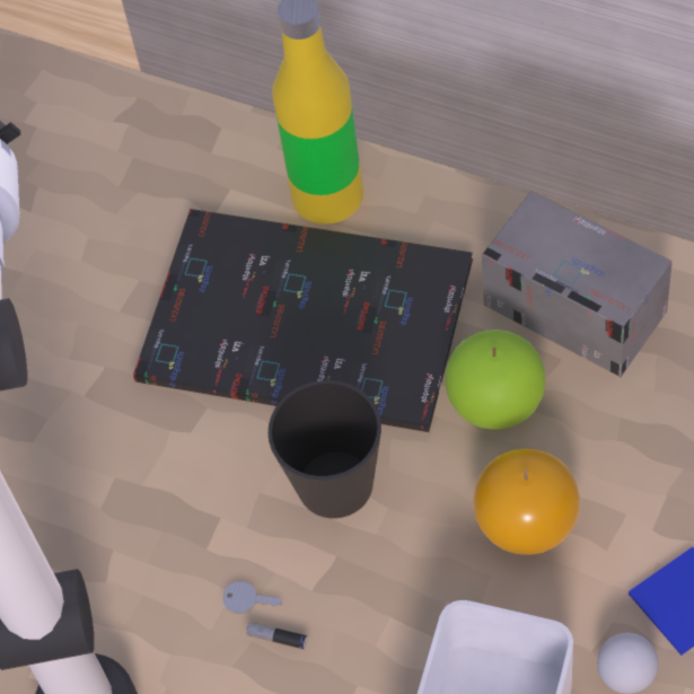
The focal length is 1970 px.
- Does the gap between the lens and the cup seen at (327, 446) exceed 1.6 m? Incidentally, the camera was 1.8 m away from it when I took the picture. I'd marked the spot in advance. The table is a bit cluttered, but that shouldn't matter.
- Yes.
